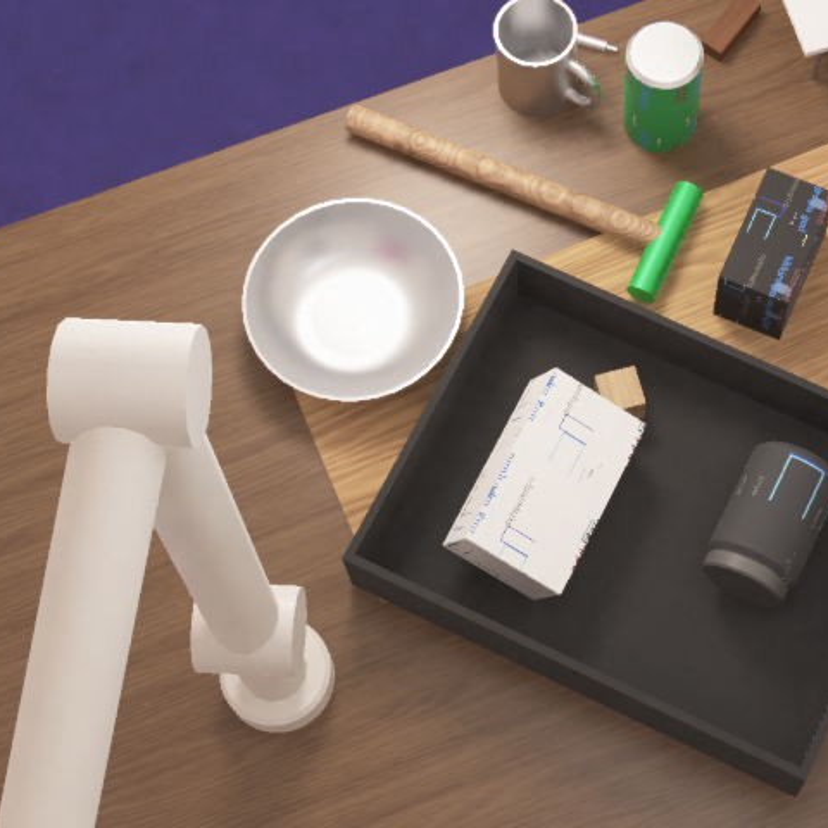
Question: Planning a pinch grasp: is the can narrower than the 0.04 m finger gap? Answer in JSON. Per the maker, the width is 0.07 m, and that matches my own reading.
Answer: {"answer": false}

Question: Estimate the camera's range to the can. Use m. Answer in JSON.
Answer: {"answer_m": 1.88}

